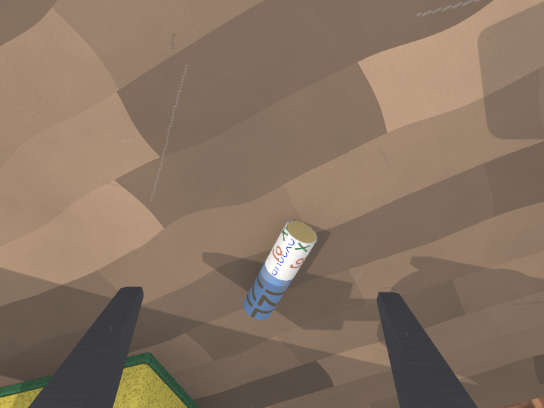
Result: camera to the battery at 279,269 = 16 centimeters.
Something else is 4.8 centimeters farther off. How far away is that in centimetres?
20.8 centimeters.
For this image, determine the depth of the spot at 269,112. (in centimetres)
13.6 centimeters.
